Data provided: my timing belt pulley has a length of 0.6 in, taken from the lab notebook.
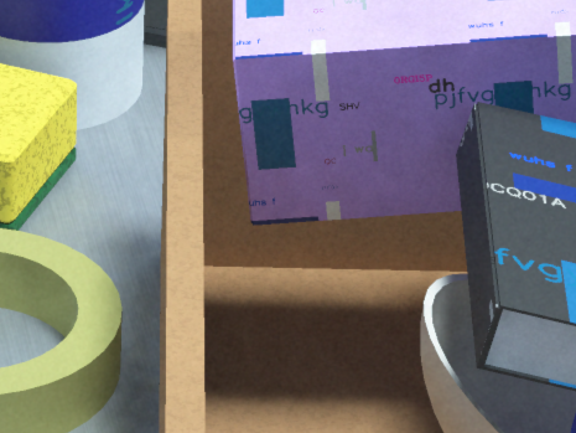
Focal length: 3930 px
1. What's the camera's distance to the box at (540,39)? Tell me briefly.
Roughly 50.1 in.
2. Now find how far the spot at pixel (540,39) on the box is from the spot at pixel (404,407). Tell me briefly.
Looks like 6.4 in.
